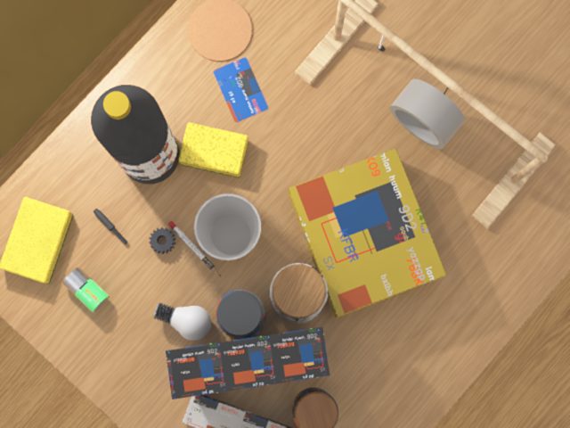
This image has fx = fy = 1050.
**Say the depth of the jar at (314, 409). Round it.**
1.4 meters

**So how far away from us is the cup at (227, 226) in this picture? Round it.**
1.5 meters

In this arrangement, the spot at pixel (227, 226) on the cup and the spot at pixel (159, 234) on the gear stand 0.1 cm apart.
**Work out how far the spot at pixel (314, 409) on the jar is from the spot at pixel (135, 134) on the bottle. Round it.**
0.4 meters

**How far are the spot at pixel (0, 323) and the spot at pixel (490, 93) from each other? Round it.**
1.1 meters

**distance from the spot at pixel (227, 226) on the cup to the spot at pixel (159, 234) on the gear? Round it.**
Roughly 0.1 meters. The 0.1 cm figure must have the wrong number or unit.

